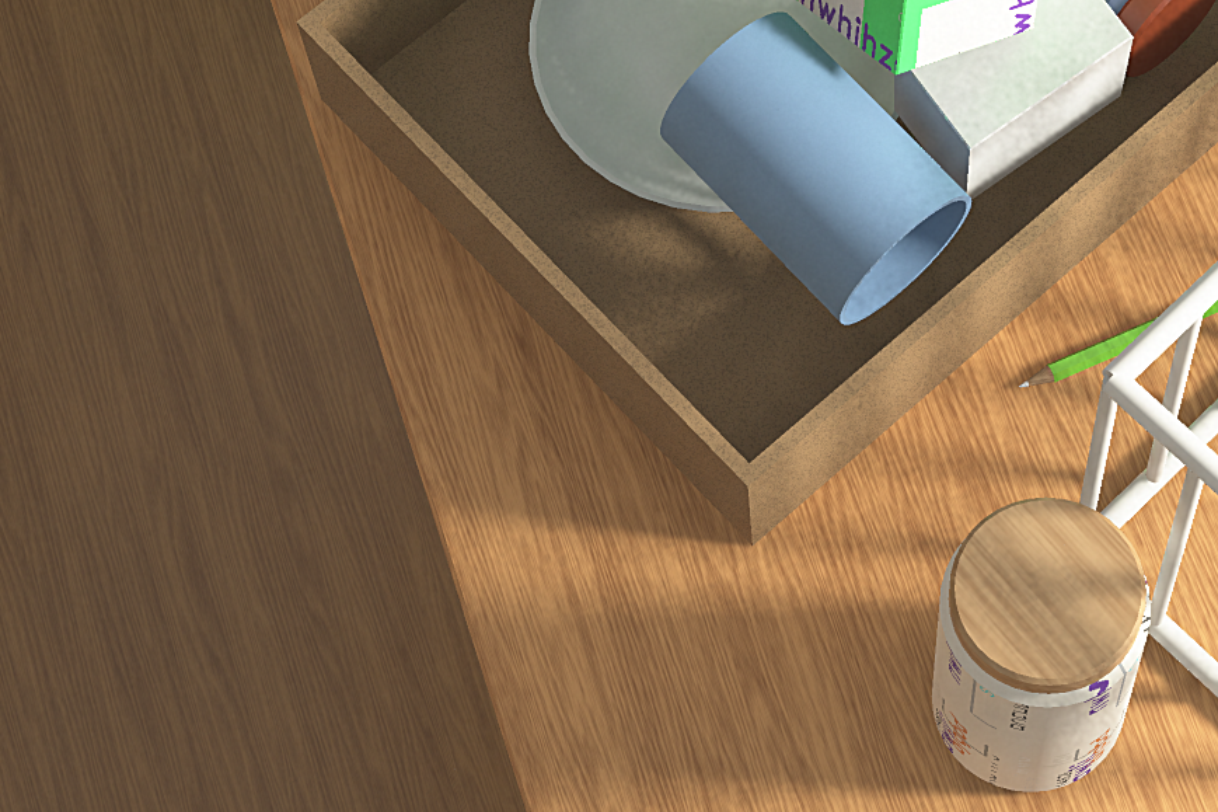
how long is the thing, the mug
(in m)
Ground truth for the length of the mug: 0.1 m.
0.1 m

